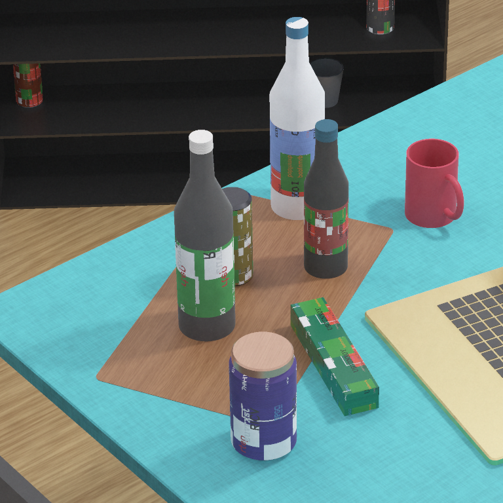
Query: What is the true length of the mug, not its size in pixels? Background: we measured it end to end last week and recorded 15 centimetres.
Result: 15 centimetres.
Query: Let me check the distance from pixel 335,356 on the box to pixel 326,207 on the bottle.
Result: I get 28 centimetres.
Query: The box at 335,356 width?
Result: 7 centimetres wide.
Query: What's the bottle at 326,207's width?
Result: 7 centimetres wide.
